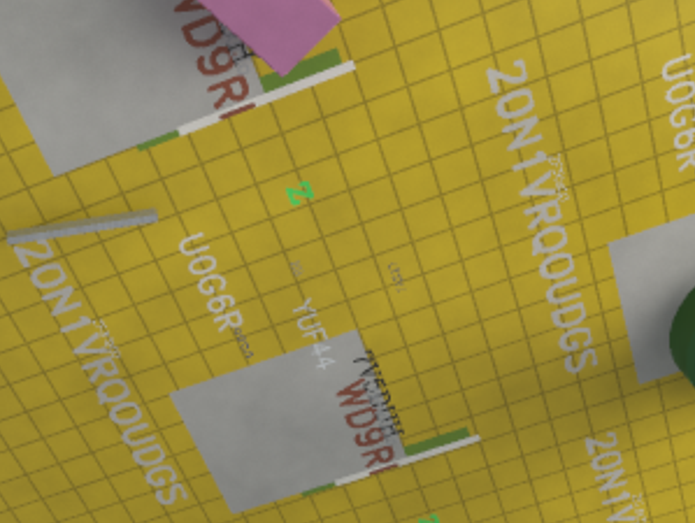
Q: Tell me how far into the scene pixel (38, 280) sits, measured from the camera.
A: 42.7 cm
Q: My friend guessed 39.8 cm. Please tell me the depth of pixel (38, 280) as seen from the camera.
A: 42.7 cm
